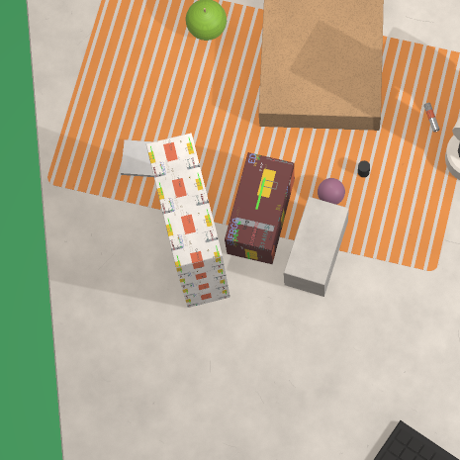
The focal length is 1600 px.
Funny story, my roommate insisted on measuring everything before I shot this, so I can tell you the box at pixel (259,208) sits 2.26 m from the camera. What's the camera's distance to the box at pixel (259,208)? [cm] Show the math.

Distance from the camera ~ 226.0 cm (given)
No estimate is needed, so the answer is 226.0 cm.
